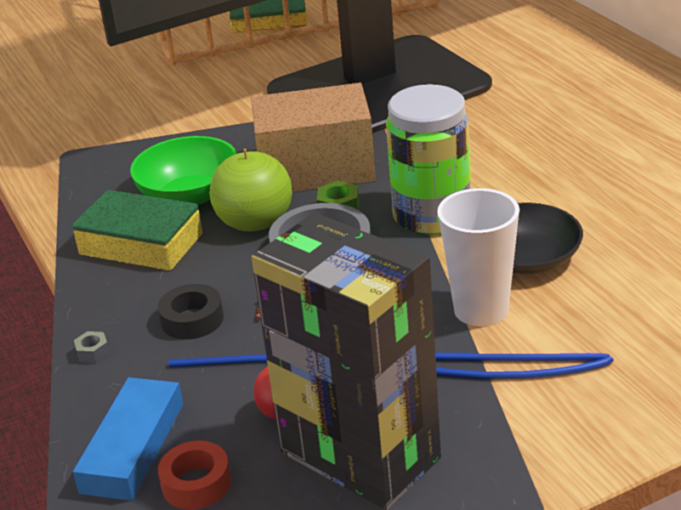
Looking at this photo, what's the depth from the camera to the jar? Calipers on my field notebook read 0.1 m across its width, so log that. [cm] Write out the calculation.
Actual size ~ 7.4 cm
Edge pixels: (389, 162), (470, 156)
Size in the image = sqrt((470 - 389)**2 + (162 - 156)**2) = 81 px
Focal length ~ 1260 px
Distance = focal length * actual size / size in the image = 1260 * 7.4 / 81 = 115.1 cm
